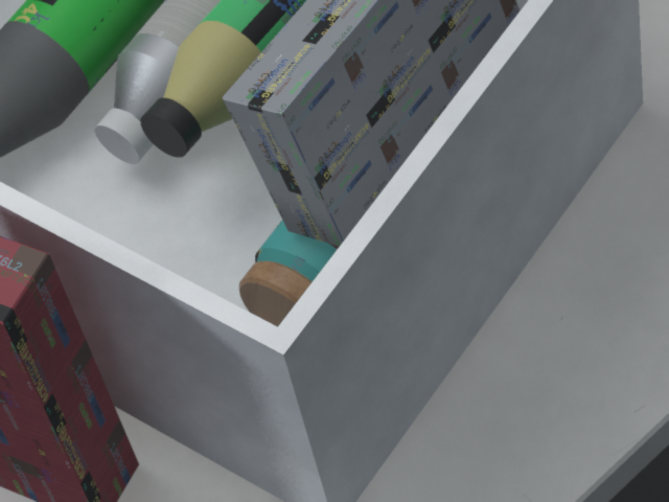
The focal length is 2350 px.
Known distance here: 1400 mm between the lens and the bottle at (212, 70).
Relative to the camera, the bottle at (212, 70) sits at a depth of 1400 mm.
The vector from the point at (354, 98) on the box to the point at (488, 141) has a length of 80 mm.
